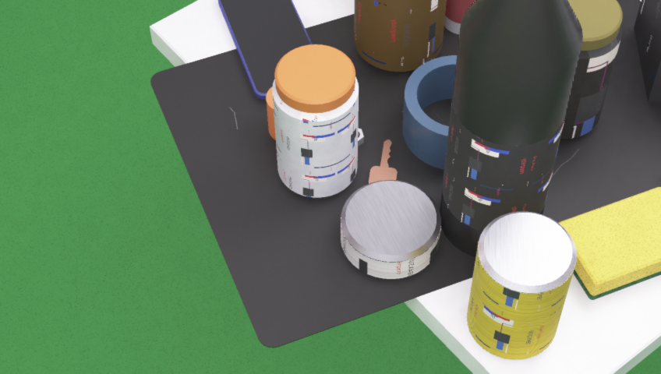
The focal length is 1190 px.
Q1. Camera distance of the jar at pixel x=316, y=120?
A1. about 967 millimeters

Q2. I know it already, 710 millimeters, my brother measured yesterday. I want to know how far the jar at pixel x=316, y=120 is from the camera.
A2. 710 millimeters

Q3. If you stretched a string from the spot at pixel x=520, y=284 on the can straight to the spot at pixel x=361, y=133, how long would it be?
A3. about 200 millimeters

